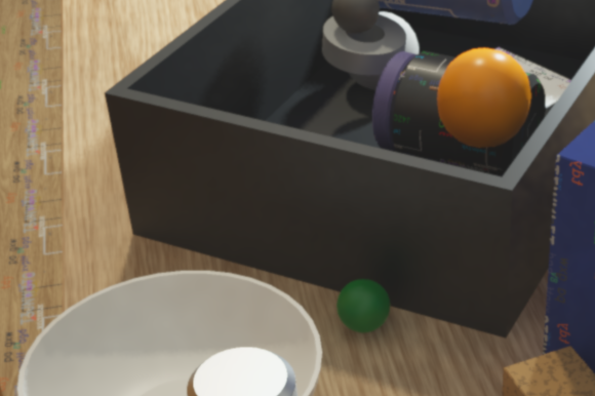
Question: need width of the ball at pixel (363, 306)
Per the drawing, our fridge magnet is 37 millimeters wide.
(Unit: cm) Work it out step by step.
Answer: Depth: about 81.0 cm
Endpoints: (336, 305), (389, 305)
Apparent span = 389 - 336 = 53 px
Focal length: about 1220 px
Actual span = depth * apparent span / focal length = 81.0 * 53 / 1220 = 3.5 cm
